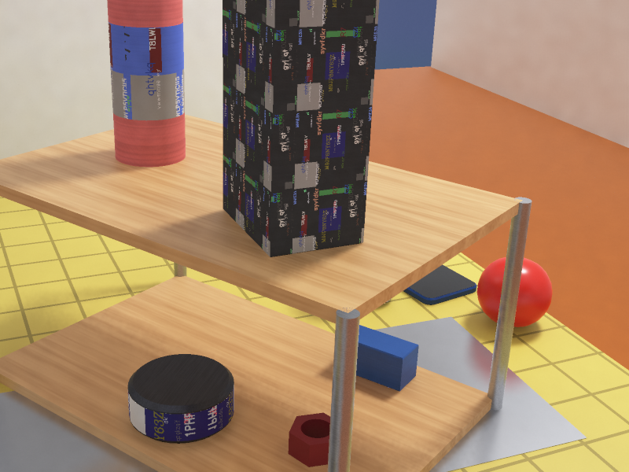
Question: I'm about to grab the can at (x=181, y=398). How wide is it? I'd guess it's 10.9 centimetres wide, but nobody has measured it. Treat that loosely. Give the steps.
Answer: Distance from the camera ≈ 69.2 cm
Opposite edges: (128, 398), (233, 398)
Apparent size = 233 − 128 = 105 px
Focal length ≈ 880 px
Actual size = distance from the camera × apparent size / focal length = 69.2 × 105 / 880 = 8.3 cm
